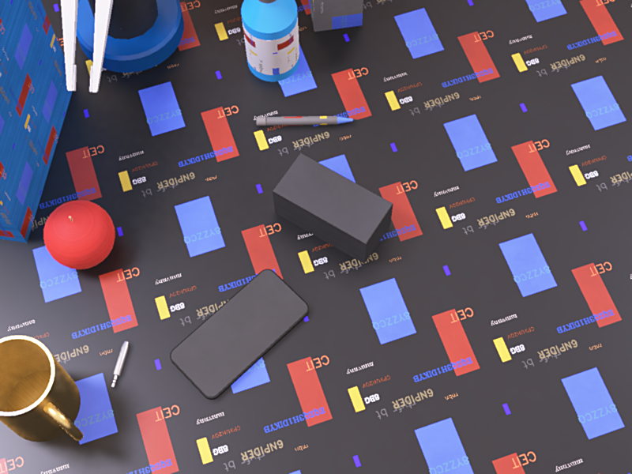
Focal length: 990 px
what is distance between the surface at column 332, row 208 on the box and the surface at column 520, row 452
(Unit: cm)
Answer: 33.4 centimetres
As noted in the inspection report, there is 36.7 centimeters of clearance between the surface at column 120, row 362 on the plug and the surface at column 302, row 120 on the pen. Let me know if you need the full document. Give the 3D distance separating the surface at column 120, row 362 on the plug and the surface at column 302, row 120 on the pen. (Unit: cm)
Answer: 36.7 centimetres
